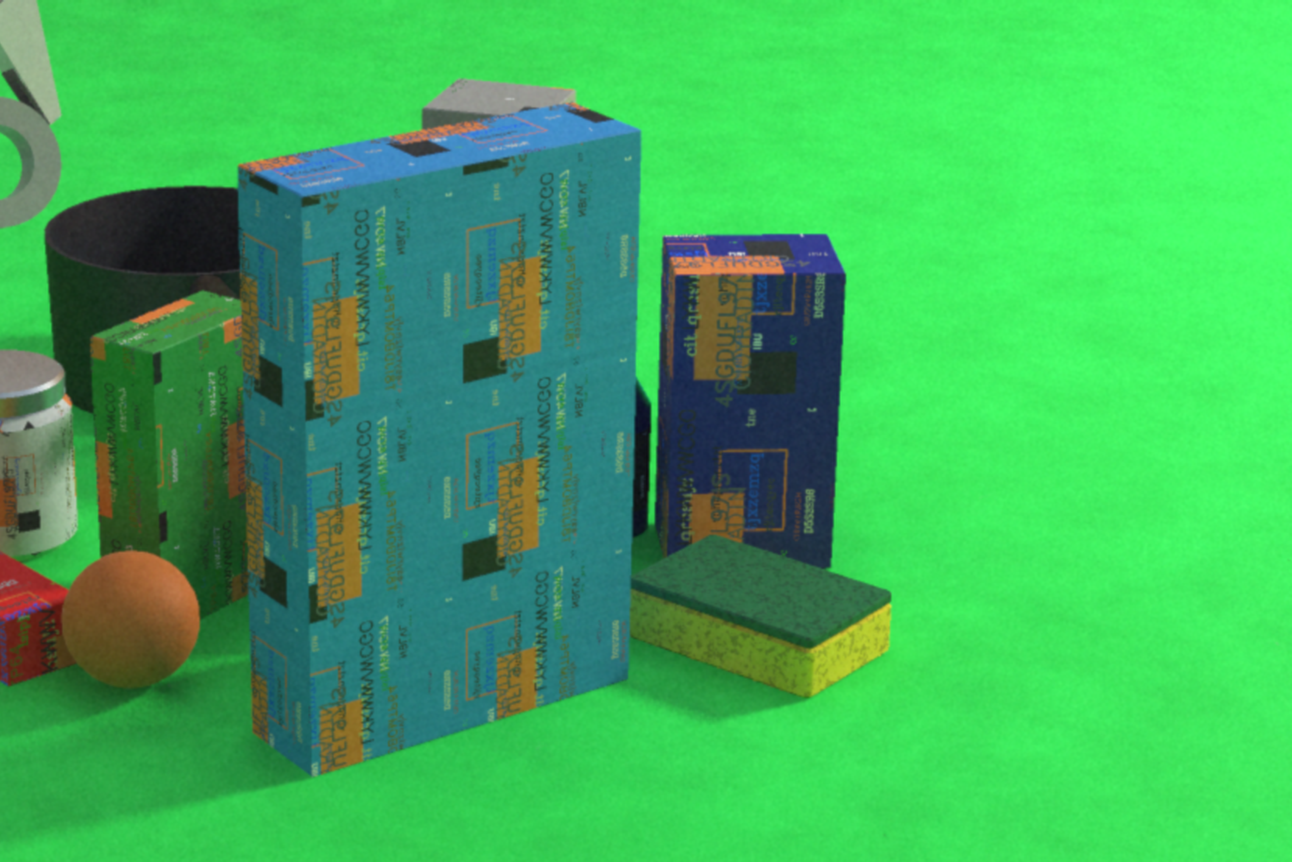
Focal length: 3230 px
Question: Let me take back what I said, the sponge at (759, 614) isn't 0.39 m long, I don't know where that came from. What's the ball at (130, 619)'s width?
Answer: My estimate is 0.06 m.

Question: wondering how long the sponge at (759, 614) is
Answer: 0.13 m.

